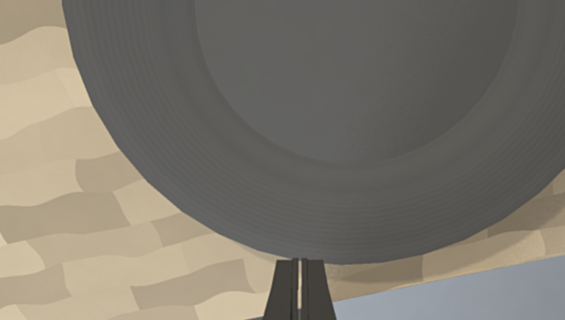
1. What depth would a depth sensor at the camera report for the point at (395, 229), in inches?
10.7 in.
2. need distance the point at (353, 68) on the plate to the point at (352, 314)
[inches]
36.1 in.
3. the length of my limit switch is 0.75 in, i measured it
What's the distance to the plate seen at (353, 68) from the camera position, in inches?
9.7 in.
